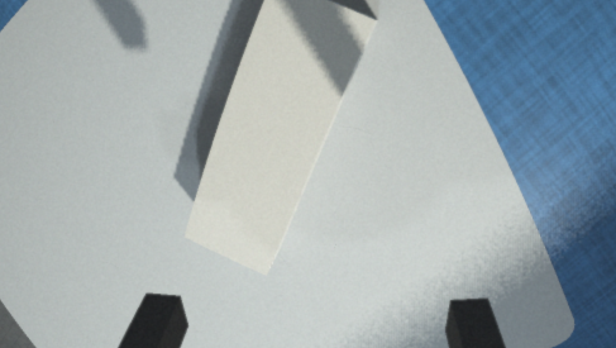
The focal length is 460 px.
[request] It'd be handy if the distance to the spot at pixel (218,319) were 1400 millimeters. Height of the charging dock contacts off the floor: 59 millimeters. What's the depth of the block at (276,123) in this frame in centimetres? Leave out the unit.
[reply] 17.2
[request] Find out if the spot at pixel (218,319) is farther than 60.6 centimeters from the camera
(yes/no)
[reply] no
